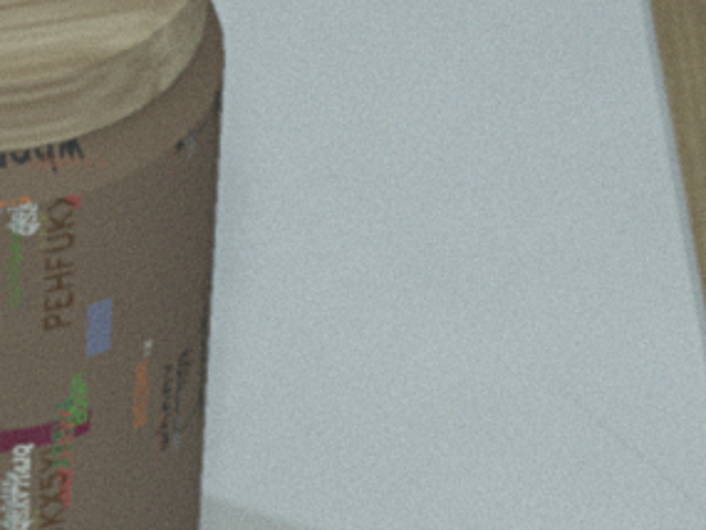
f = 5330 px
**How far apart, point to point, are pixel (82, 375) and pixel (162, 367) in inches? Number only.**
0.6

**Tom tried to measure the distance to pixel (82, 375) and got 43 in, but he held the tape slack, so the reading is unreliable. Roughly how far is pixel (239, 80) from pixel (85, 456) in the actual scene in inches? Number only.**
6.4

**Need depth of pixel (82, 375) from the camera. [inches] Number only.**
27.7

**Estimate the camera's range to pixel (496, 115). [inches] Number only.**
33.9

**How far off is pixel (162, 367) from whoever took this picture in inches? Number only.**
28.1

